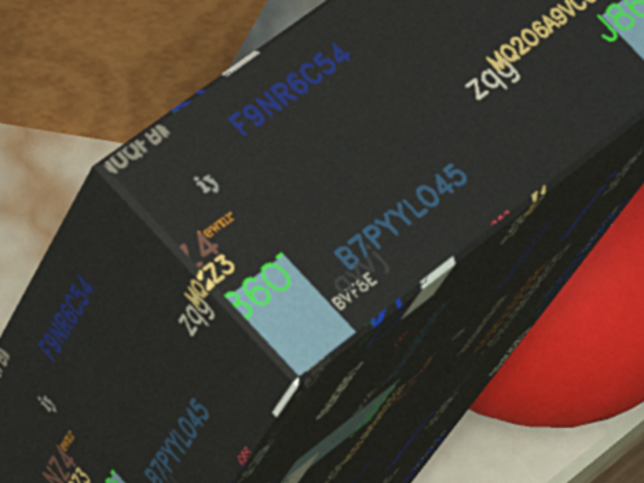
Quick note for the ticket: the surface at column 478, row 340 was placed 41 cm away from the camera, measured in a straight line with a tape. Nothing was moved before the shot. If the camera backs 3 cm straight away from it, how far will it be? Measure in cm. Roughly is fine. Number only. 44
